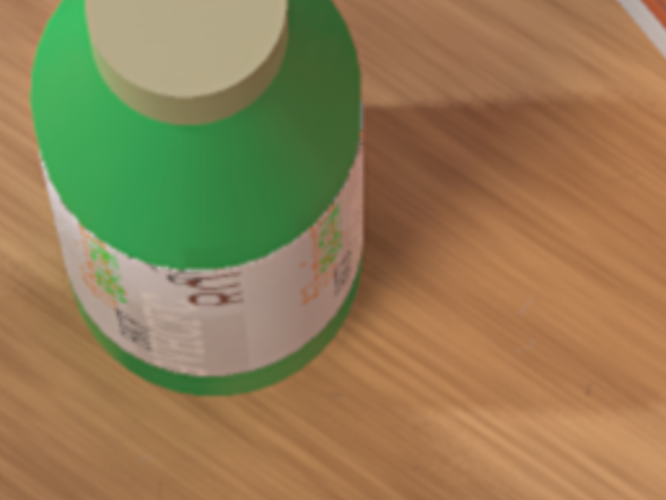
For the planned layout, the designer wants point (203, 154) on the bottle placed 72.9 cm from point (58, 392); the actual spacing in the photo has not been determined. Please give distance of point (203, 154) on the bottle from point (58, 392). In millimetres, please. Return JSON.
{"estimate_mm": 113}
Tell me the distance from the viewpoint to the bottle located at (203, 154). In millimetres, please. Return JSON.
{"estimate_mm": 648}
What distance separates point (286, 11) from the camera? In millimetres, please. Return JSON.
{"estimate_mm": 635}
